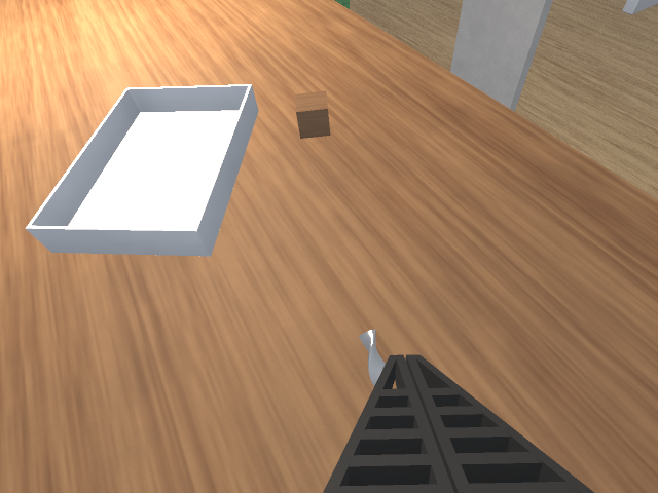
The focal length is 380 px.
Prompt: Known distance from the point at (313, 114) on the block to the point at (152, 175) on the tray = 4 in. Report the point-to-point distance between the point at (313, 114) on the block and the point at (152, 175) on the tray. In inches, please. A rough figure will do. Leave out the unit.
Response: 4

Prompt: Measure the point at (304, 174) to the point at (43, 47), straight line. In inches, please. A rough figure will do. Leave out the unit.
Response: 12

